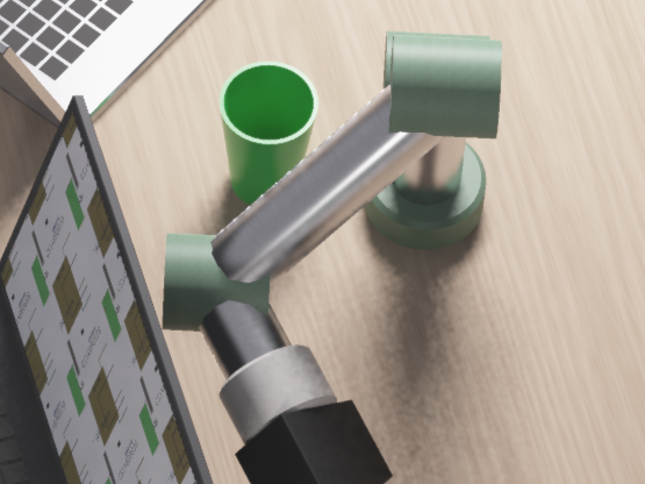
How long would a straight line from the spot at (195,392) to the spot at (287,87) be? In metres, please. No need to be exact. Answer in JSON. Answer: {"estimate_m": 0.2}
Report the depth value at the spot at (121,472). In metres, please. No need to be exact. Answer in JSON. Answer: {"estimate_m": 3.9}
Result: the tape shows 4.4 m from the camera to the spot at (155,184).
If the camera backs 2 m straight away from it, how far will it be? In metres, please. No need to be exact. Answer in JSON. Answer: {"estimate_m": 6.4}
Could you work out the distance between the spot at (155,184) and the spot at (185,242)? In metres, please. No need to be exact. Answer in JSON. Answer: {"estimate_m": 0.3}
